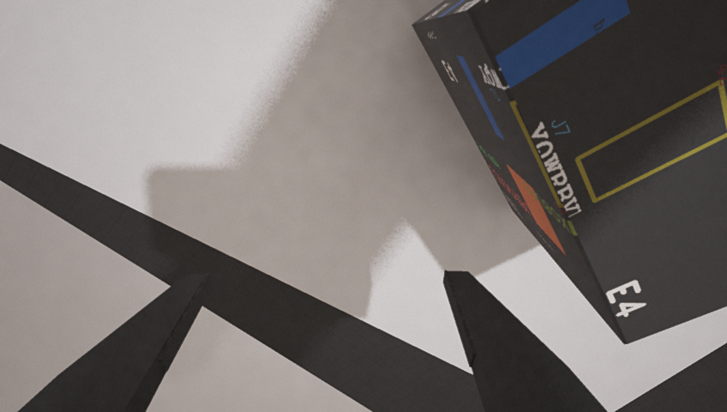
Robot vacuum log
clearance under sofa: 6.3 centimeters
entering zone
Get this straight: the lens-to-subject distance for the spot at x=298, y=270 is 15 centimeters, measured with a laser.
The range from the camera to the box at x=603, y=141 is 5 centimeters.
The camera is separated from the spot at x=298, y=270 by 15 centimeters.
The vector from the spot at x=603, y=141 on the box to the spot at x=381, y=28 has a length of 8 centimeters.
